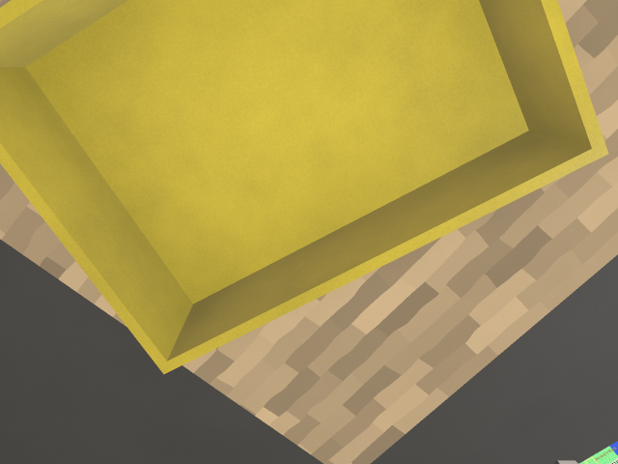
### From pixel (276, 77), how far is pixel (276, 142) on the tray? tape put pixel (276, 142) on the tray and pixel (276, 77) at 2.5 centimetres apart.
You said it's 2.5 centimetres.

